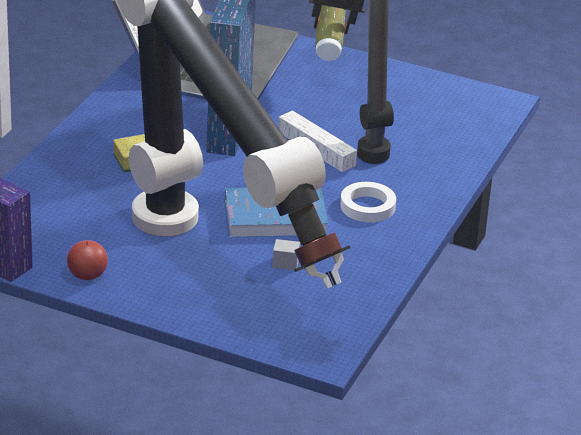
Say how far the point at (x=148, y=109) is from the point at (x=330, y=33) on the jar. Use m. 0.64
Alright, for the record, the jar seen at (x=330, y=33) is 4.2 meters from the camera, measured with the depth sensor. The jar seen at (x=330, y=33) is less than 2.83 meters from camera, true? No.
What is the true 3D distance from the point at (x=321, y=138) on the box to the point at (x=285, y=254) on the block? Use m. 0.4
